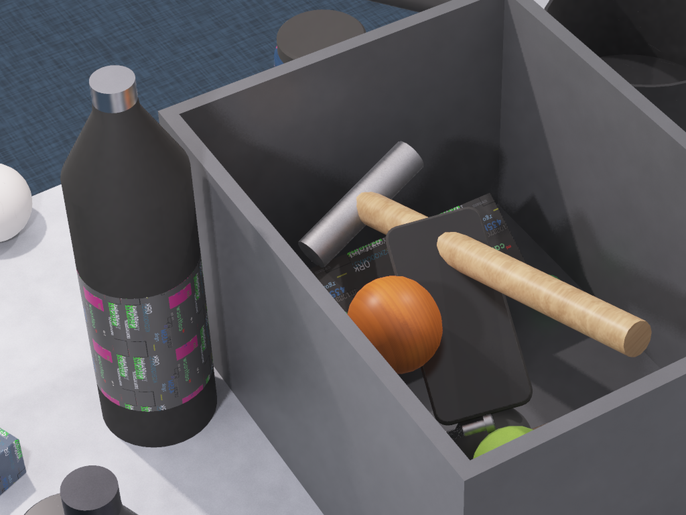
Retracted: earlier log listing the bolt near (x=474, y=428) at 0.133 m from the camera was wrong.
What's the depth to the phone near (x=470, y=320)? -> Estimated at 1.301 m.
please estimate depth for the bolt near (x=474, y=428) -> I'd say 1.26 m.
